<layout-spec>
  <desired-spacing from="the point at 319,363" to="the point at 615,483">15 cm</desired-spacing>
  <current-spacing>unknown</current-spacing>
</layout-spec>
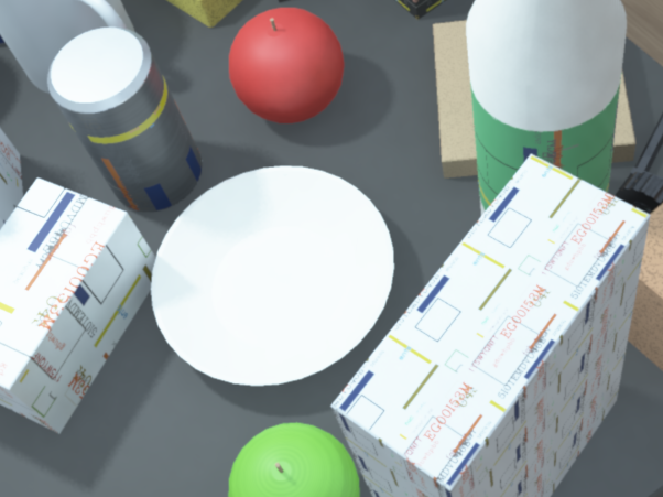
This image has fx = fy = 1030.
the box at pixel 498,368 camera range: 40 cm
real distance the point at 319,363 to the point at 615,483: 18 cm
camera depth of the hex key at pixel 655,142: 66 cm
